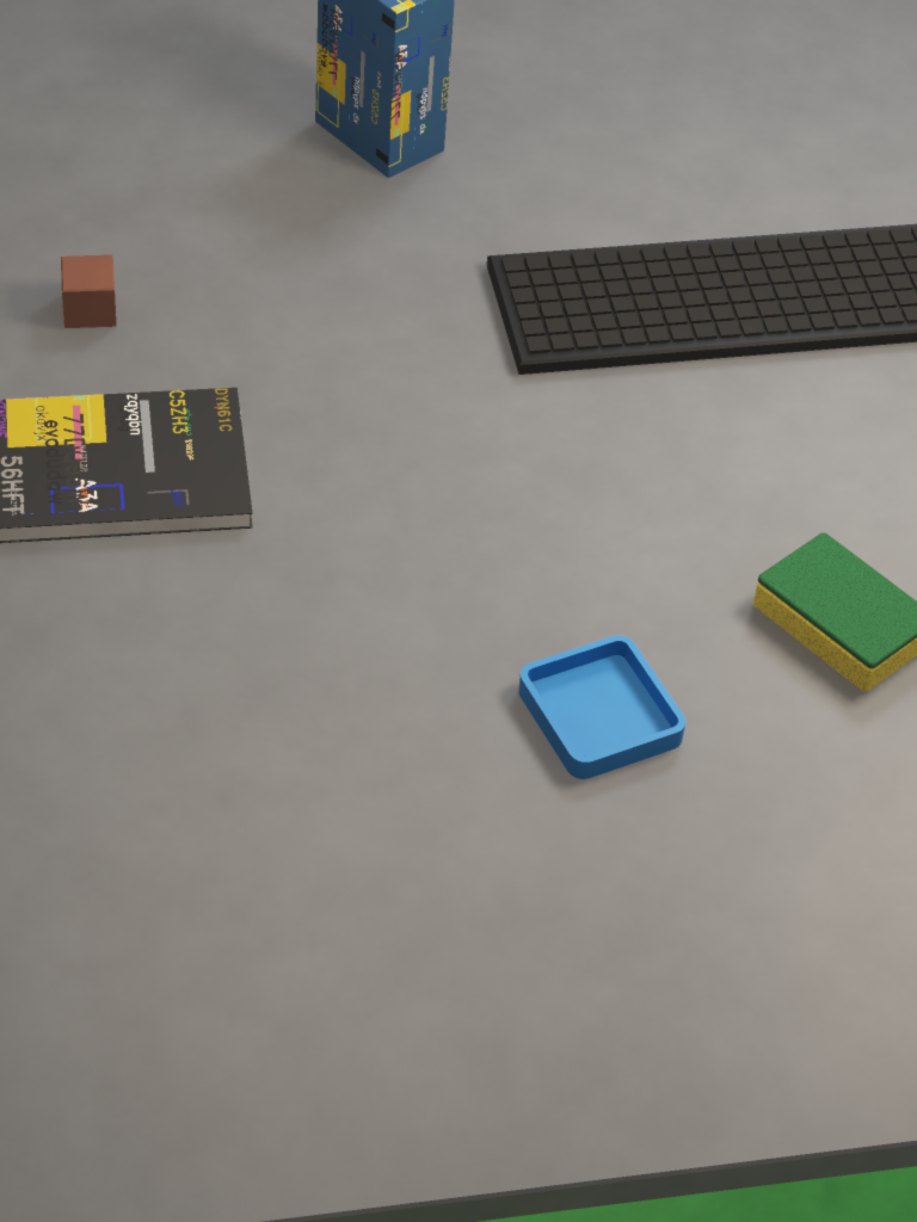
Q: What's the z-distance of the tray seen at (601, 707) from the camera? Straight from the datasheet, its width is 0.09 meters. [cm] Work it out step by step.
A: Real size: about 9.0 cm, as given
Edge pixels: (540, 727), (662, 685)
Size in the image = sqrt((662 - 540)^2 + (727 - 685)^2) = 129 px
Focal length: about 2550 px
Depth = focal length * real size / size in the image = 2550 * 9.0 / 129 = 177.9 cm
